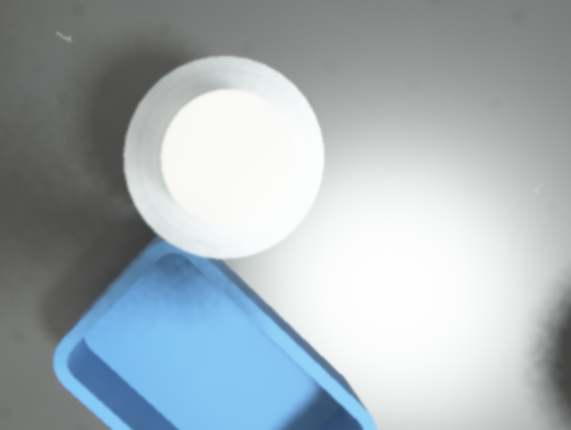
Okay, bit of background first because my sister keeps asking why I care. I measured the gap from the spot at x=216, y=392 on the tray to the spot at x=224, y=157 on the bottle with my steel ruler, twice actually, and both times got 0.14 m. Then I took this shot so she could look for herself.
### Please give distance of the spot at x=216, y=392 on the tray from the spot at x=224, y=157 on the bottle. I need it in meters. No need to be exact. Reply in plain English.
No need to estimate: it's 0.14 m.

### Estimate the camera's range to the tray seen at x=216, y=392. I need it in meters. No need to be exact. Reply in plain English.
That's 0.27 m.

